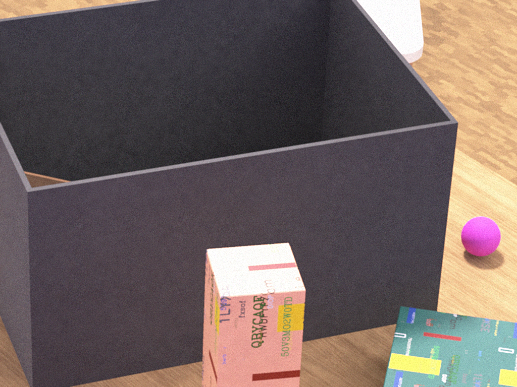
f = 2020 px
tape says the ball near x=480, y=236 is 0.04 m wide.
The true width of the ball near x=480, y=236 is 0.04 m.
